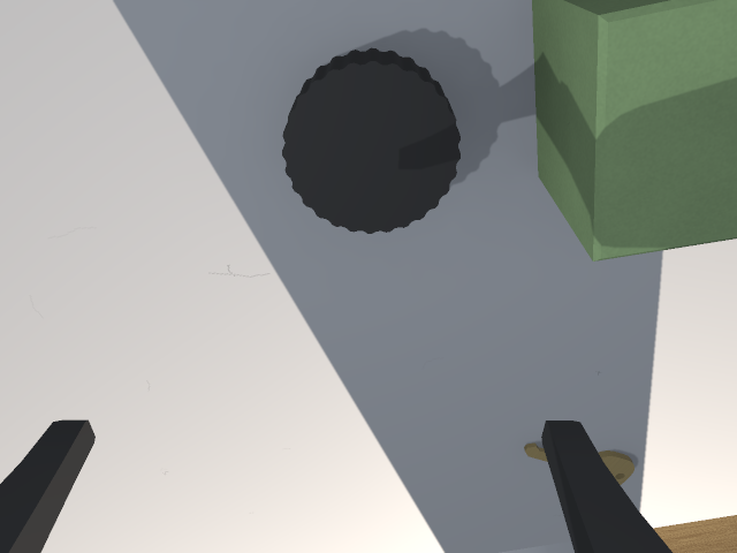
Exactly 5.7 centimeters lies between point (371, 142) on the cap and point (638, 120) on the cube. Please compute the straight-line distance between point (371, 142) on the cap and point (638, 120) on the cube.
5.7 centimeters
